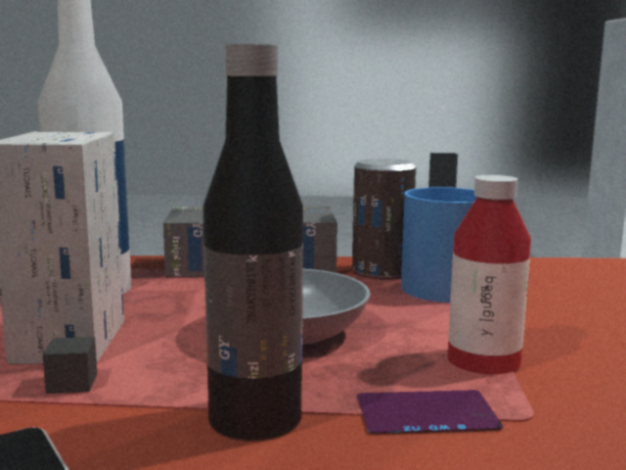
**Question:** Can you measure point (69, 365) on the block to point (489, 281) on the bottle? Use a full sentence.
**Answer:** The straight-line distance between point (69, 365) on the block and point (489, 281) on the bottle is 29.8 centimetres.

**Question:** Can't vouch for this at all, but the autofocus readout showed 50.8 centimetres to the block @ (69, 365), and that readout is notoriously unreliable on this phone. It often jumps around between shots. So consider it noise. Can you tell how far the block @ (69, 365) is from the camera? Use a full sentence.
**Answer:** Relative to the camera, the block @ (69, 365) sits at a depth of 48.4 centimetres.

